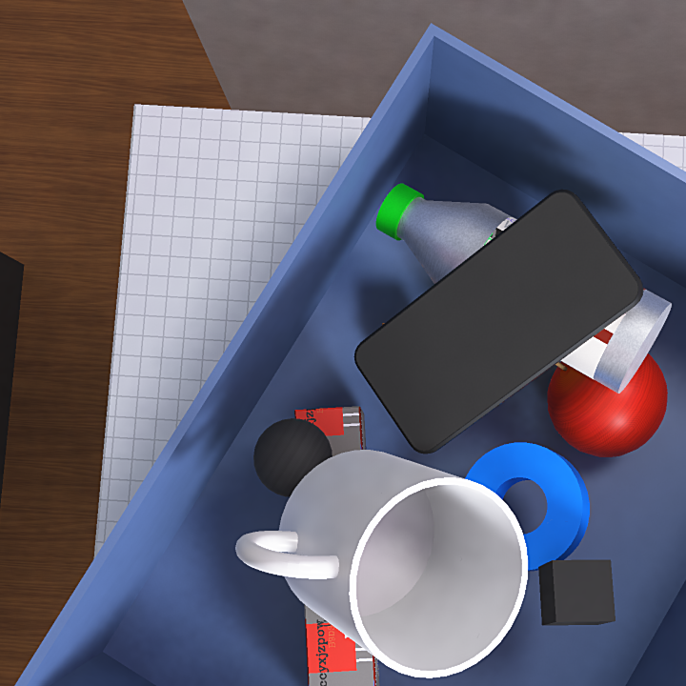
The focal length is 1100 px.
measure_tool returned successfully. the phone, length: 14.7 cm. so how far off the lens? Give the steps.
Physical size = 14.7 cm (your figure)
Edge pixels: (384, 406), (609, 237)
Size in the image = √((609 - 384)² + (406 - 237)²) = 281 px
Depth = focal length × physical size / size in the image = 1100 × 14.7 / 281 = 57.5 cm
